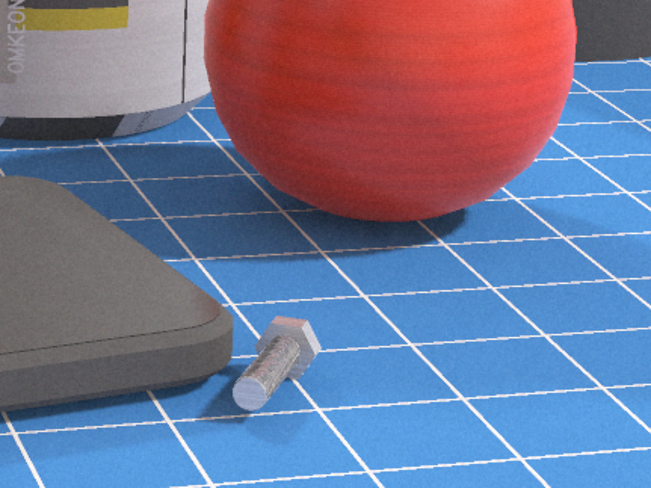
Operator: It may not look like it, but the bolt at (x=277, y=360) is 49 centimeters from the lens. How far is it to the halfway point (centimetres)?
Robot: 24.5 centimeters.
